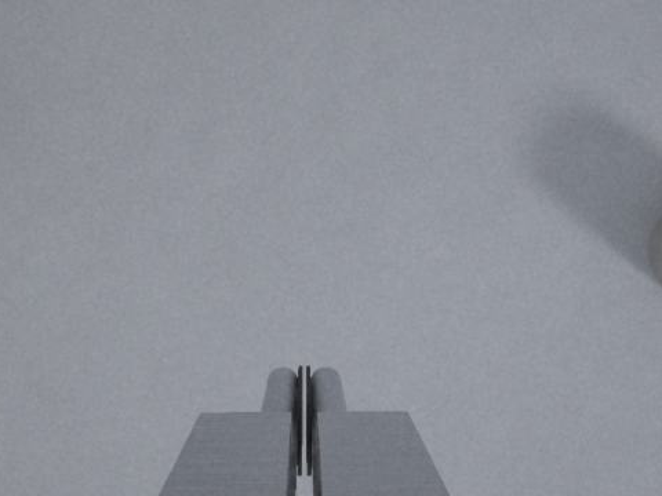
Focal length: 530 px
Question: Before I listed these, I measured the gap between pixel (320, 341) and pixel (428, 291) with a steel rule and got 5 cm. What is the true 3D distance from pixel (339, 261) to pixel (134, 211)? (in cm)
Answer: Straight line: 8.8 cm.

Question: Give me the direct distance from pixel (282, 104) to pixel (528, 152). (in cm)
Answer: It comes to 10.5 cm.

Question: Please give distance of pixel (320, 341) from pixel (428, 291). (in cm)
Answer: From what you told me, 5 cm.

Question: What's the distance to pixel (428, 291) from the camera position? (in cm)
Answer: The camera is 22.6 cm from pixel (428, 291).

